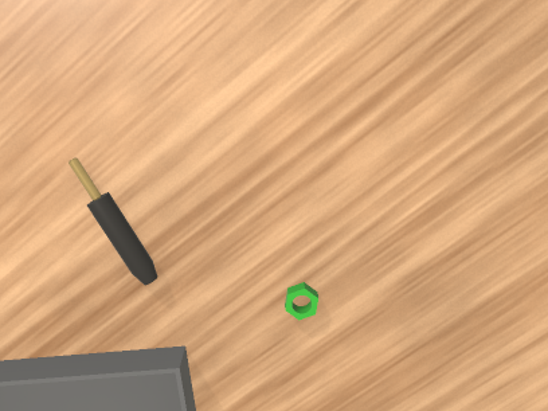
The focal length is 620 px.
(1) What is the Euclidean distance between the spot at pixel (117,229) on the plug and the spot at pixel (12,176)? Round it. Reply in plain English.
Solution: ~5 cm
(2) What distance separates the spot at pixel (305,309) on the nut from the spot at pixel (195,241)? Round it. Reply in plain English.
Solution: I'd say 5 cm.
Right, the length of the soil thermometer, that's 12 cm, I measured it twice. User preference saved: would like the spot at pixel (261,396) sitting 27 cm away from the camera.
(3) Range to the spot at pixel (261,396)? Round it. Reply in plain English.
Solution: The depth is 28 cm.
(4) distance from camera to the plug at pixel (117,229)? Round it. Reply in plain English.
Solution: It's 24 cm away.
